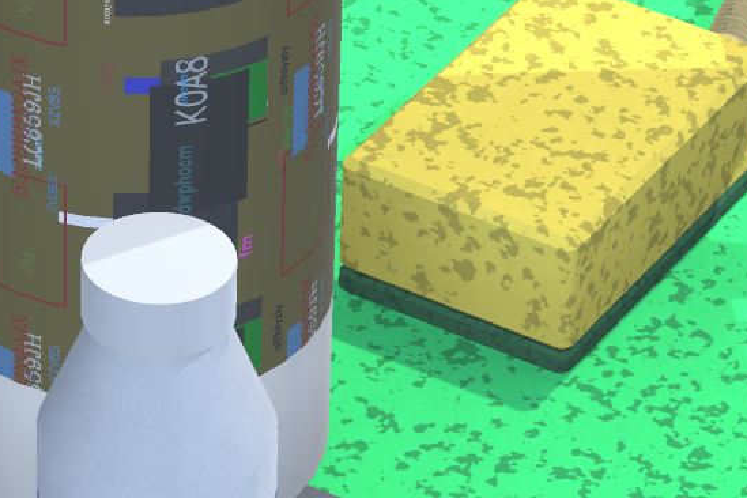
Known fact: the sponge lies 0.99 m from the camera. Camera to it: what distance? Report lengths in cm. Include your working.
Depth ≈ 99.0 cm (as stated)
There's nothing to calculate: the depth is 99.0 cm.
